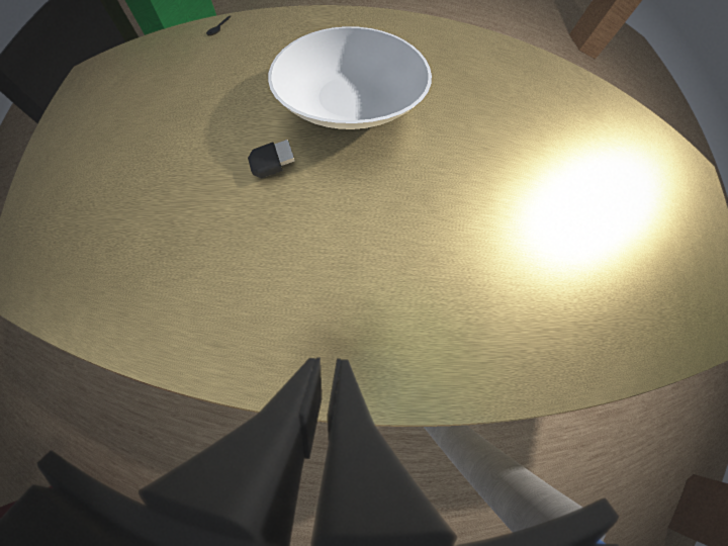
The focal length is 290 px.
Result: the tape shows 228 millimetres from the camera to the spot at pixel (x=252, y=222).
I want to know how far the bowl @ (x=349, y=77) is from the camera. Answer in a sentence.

The distance from the camera to the bowl @ (x=349, y=77) is 260 millimetres.

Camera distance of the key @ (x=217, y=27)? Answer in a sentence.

Measured from the camera, the key @ (x=217, y=27) is 280 millimetres away.

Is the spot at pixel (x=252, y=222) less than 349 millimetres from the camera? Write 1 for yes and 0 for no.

1

